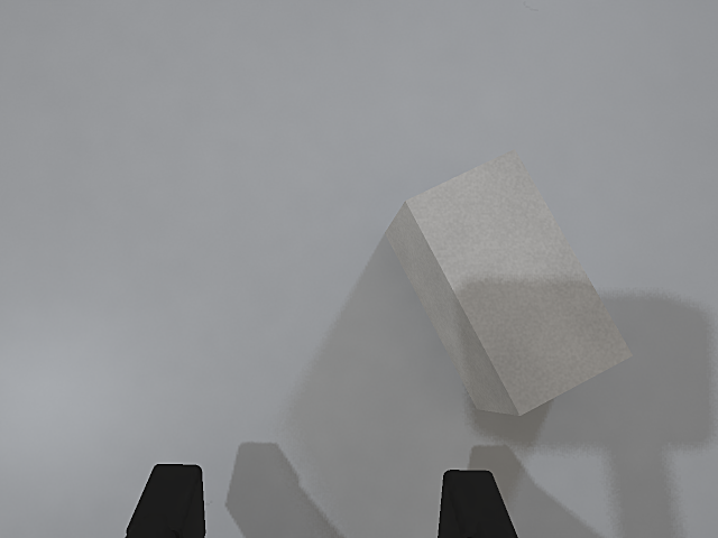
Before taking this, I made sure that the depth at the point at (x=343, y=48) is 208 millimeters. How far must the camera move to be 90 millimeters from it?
It works out to 118 millimeters.
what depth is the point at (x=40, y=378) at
The camera is 178 millimeters from the point at (x=40, y=378).
